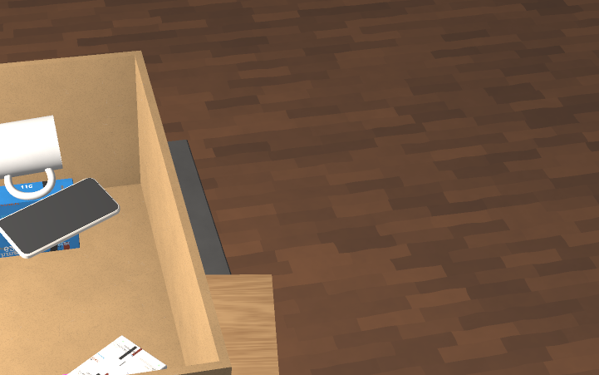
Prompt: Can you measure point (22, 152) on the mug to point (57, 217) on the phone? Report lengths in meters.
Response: 0.1 m

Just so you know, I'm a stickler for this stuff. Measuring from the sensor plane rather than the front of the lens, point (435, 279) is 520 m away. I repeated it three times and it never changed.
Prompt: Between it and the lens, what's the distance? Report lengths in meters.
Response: That 520 m doesn't fit this picture. I'd estimate 2.7 m.

